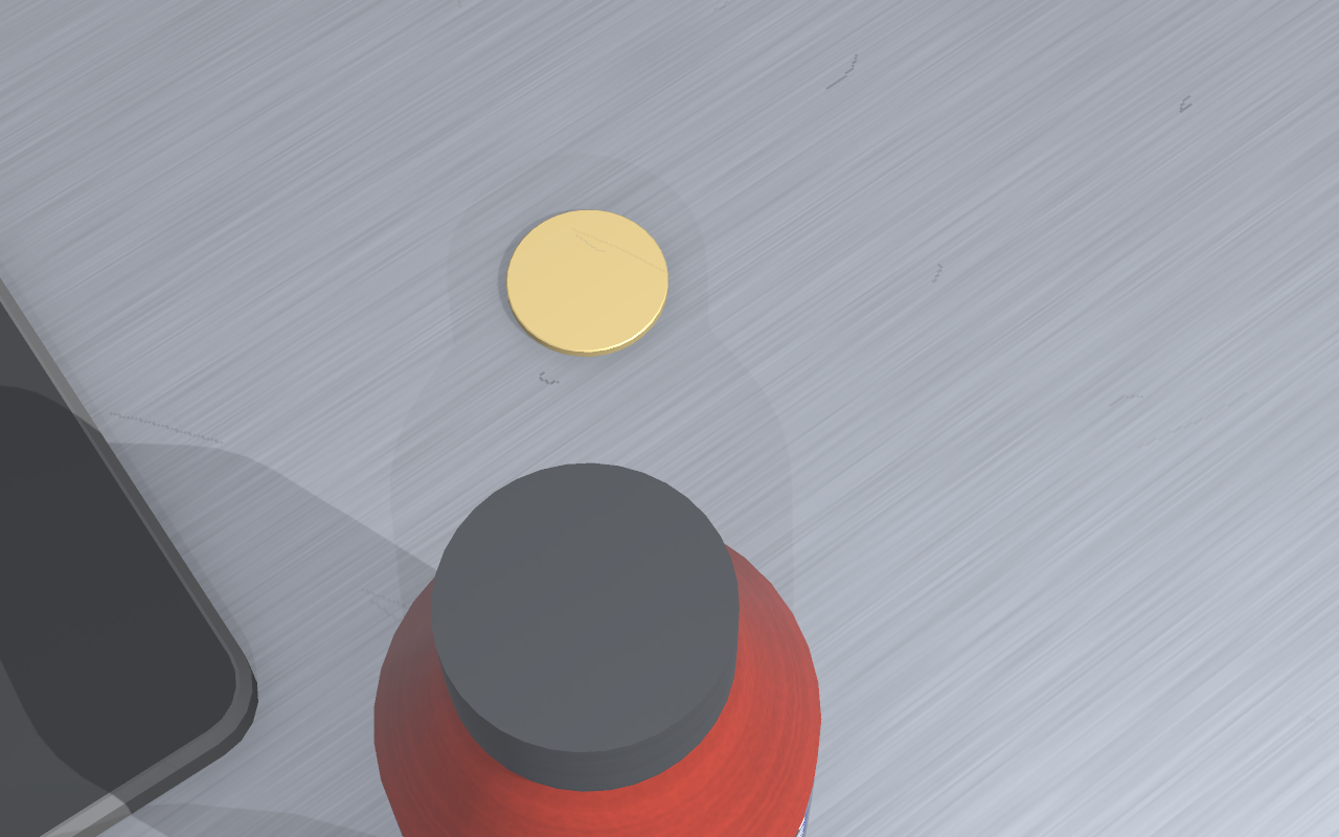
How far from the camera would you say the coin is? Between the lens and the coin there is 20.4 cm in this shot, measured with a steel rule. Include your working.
Depth ≈ 20.4 cm (given)
There's nothing to calculate: the depth is 20.4 cm.
